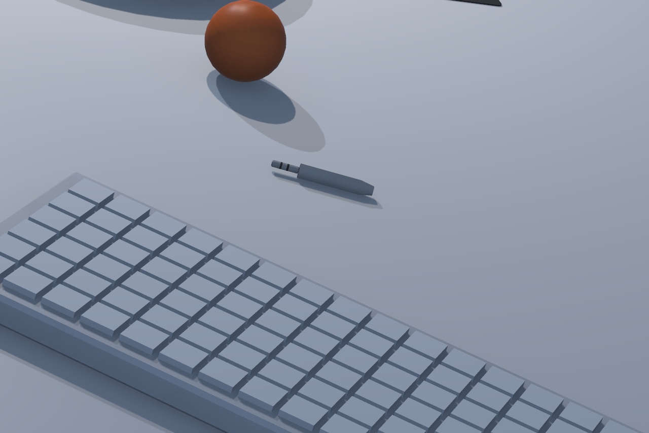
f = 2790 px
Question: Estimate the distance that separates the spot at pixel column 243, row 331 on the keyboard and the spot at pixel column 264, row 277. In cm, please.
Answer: 4.8 cm

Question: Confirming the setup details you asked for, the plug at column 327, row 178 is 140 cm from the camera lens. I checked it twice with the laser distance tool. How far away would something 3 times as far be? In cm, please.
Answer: 420 cm

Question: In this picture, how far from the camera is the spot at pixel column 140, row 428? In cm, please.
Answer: 115.8 cm

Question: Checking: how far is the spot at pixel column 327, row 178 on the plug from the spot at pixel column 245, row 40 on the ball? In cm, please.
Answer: 10.2 cm

